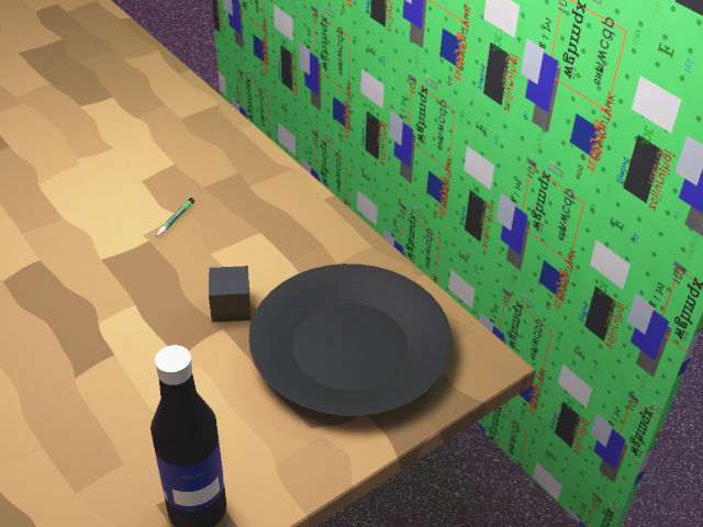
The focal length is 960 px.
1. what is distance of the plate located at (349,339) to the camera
about 1.143 meters
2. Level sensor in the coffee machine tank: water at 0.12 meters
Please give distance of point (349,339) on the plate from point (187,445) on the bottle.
about 0.324 meters
